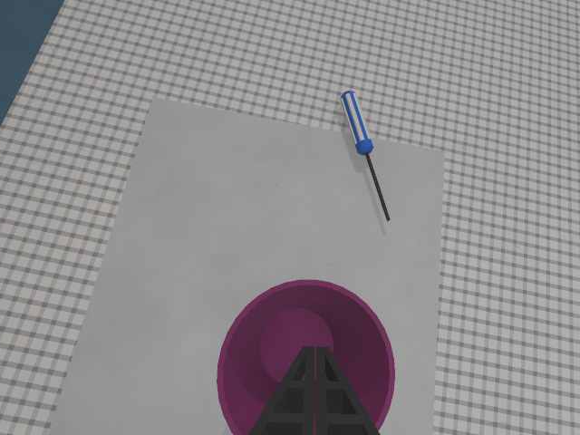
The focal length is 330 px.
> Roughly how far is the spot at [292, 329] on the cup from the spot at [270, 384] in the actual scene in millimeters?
42 mm.
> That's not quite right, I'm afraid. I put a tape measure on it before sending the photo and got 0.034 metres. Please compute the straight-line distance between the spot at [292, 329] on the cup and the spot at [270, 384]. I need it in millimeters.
34 mm.
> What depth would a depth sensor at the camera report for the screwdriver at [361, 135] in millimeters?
236 mm.
